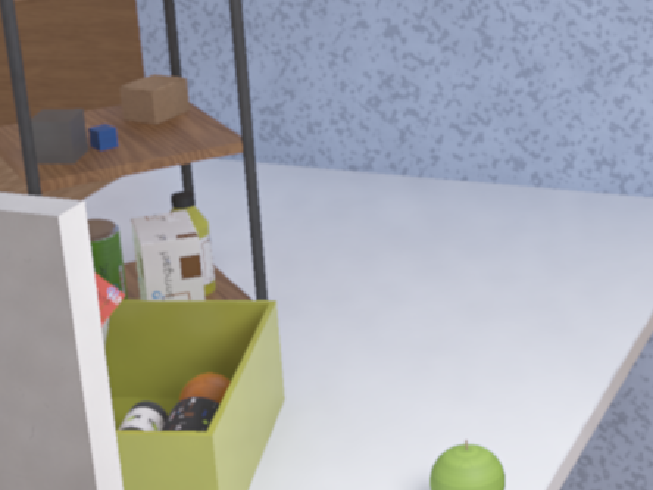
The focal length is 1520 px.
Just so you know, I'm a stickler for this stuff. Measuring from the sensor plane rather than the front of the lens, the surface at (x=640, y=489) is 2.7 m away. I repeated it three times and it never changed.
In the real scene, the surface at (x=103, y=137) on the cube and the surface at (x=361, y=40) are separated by 0.7 m, point to point.
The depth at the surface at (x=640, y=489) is 2.7 m.
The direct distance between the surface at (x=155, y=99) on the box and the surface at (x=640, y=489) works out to 1.2 m.
